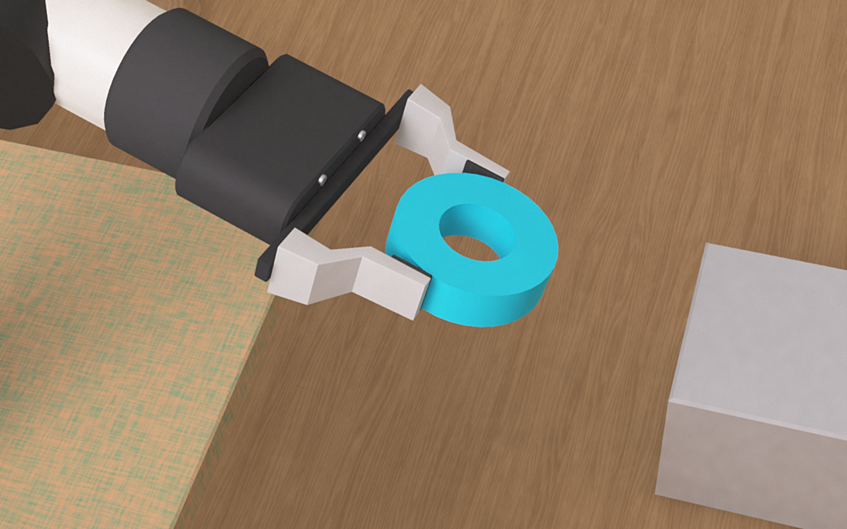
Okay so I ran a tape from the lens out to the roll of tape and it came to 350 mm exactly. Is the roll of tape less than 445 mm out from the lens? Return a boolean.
true
